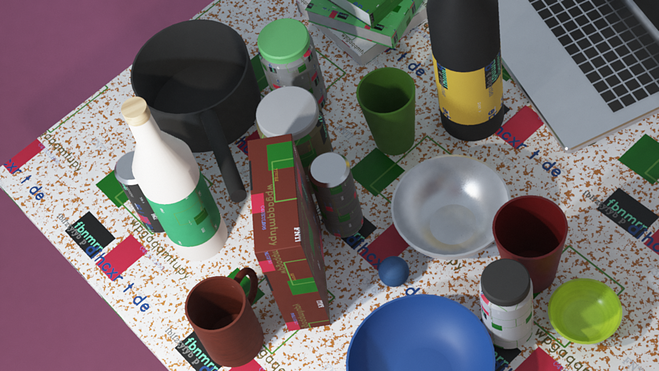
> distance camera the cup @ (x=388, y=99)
Roughly 1.55 metres from the viewpoint.
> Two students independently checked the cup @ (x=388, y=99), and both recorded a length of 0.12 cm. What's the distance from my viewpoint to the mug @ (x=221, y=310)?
It's roughly 1.45 metres from the lens.
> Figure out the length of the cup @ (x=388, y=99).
About 0.12 metres, going by the photo. Is 0.12 cm a typo?
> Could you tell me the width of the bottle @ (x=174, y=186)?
That'd be about 0.07 metres.
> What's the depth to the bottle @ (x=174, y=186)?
Somewhere near 1.37 metres.
